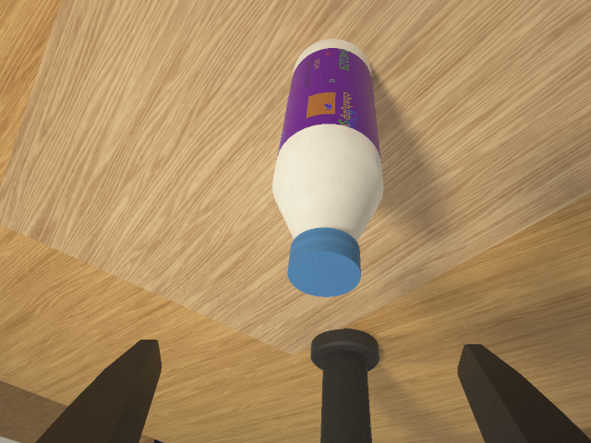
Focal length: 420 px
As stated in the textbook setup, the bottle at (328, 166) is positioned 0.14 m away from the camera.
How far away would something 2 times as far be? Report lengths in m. It works out to 0.28 m.
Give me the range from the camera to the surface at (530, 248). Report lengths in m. That's 0.305 m.
